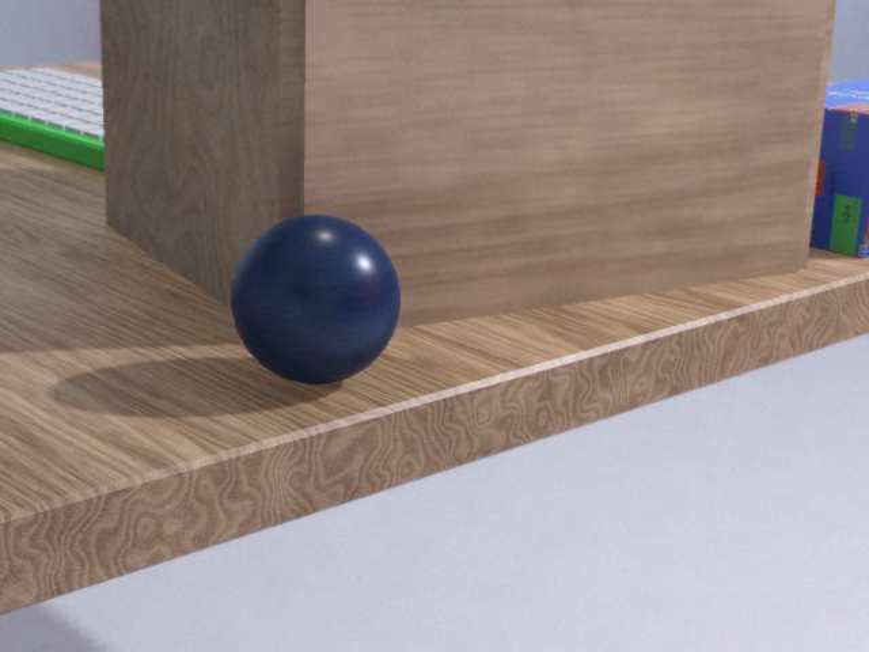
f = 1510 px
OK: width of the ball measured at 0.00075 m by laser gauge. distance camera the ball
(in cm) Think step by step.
0.00075 m can't be right, so I'll go by the picture.
True size ≈ 5.5 cm
Edge pixels: (231, 299), (399, 299)
Size in pixels = 399 - 231 = 168 px
Distance from the camera = focal length × true size / size in pixels = 1510 × 5.5 / 168 = 49.4 cm
